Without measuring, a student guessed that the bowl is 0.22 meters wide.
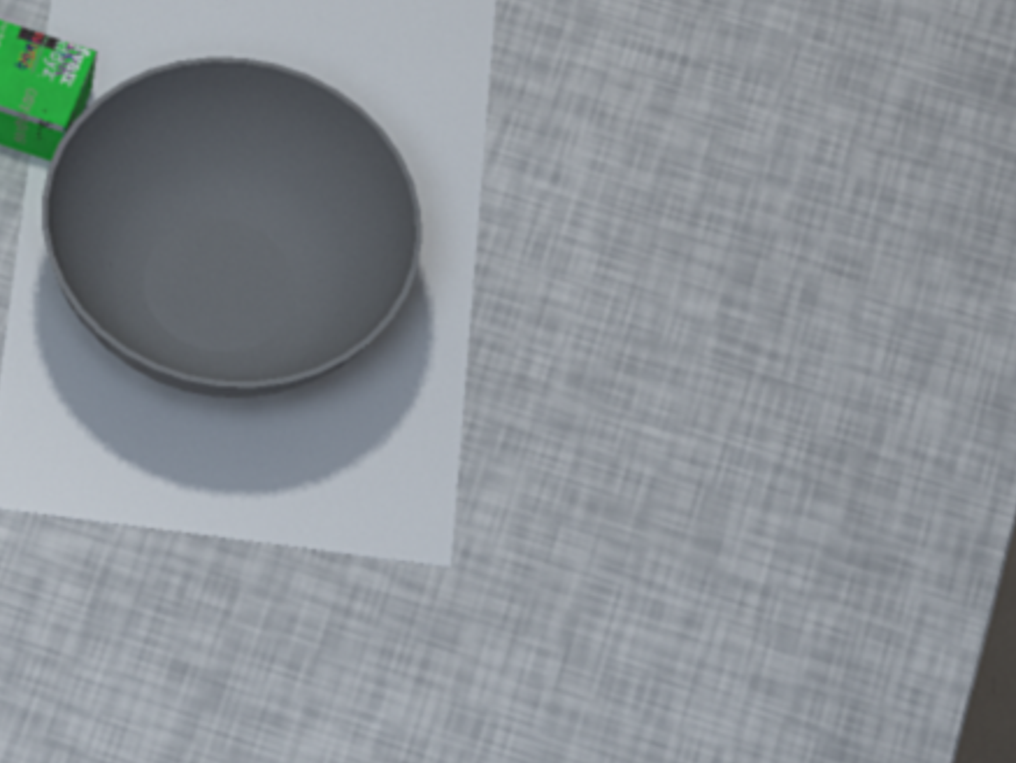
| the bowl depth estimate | 2.38 meters. |
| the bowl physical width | 0.18 meters. |
